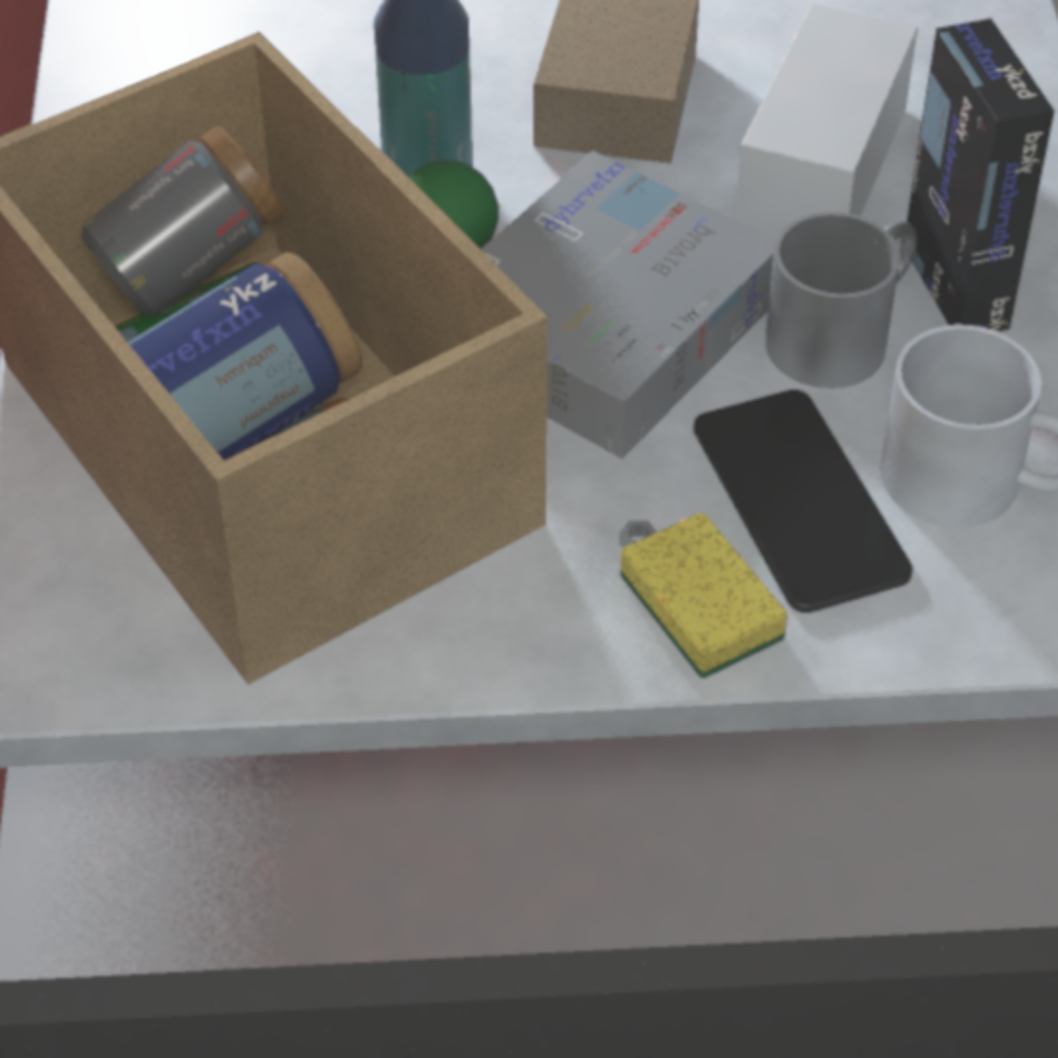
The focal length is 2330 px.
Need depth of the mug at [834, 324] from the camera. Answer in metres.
about 1.39 meters

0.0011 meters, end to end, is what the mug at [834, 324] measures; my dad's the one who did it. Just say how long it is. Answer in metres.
About 0.11 meters, going by the photo. Is 0.0011 meters a typo?

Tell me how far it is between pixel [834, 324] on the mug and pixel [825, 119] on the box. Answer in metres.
about 0.17 meters

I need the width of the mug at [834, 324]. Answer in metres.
about 0.07 meters

